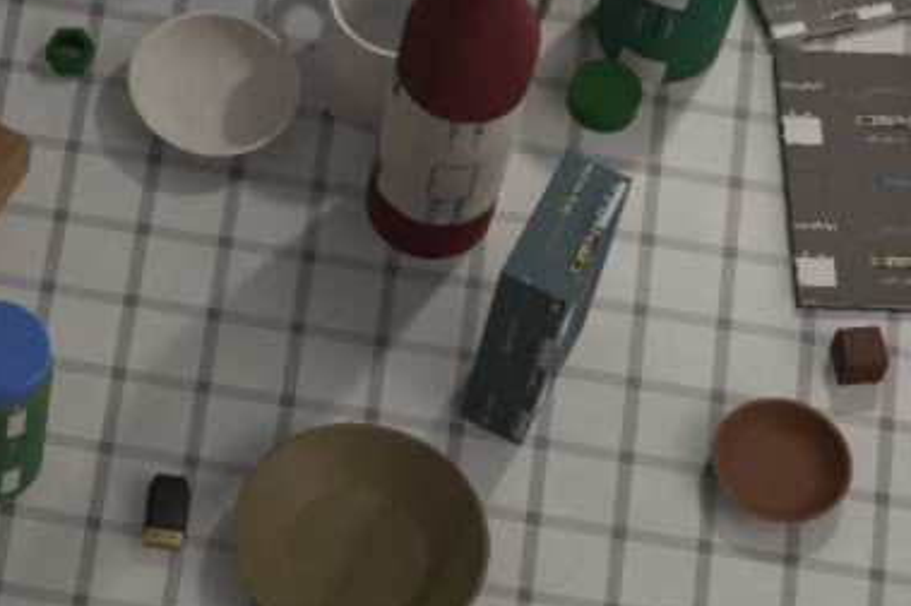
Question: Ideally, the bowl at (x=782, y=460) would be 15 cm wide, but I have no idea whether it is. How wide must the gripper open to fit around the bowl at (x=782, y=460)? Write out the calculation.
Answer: Distance from the camera: about 247.8 cm
Opposite edges: (732, 411), (829, 508)
Apparent size = sqrt((829 - 732)^2 + (508 - 411)^2) = 137 px
Focal length: about 4340 px
Real size = distance from the camera * apparent size / focal length = 247.8 * 137 / 4340 = 7.8 cm
